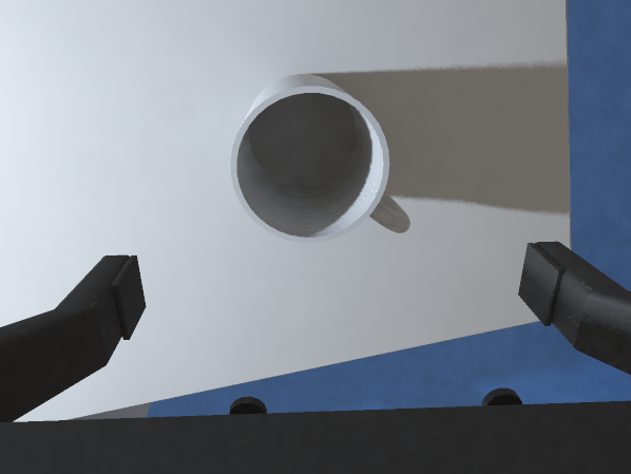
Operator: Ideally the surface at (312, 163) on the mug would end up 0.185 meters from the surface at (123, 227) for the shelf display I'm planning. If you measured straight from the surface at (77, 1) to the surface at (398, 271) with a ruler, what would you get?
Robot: Roughly 0.277 meters in a straight line.
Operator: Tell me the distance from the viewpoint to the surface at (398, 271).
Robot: The depth is 0.371 meters.
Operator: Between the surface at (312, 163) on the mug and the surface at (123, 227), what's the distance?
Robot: I'd say 0.142 meters.
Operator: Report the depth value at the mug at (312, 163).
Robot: Close to 0.332 meters.
